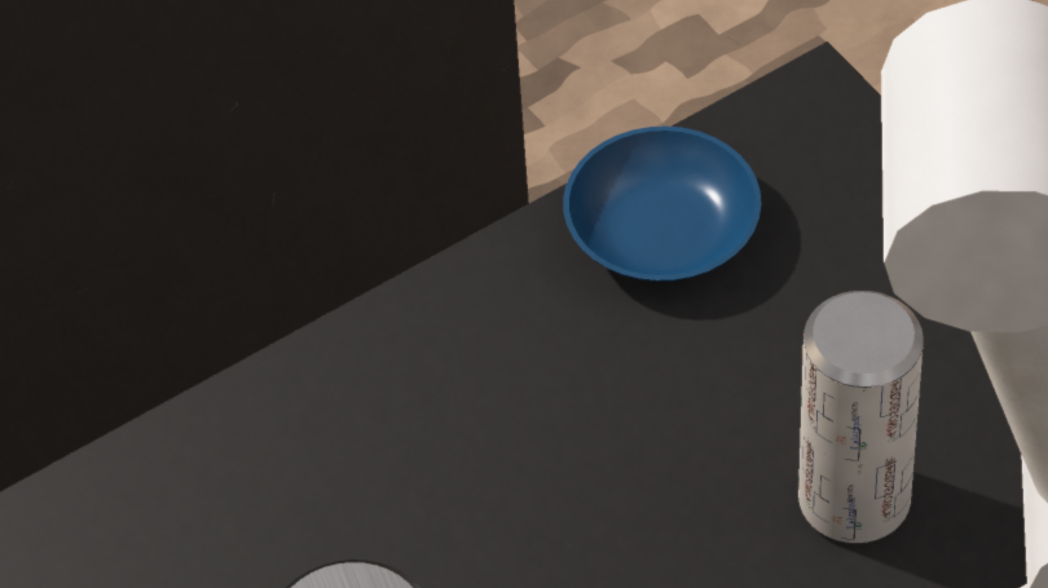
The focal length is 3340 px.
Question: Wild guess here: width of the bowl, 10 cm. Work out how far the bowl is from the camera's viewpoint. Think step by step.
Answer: Actual size ~ 9.8 cm
Edges: (563, 204), (760, 204)
Size in the image = 760 - 563 = 197 px
Depth = focal length * actual size / size in the image = 3340 * 9.8 / 197 = 166.2 cm
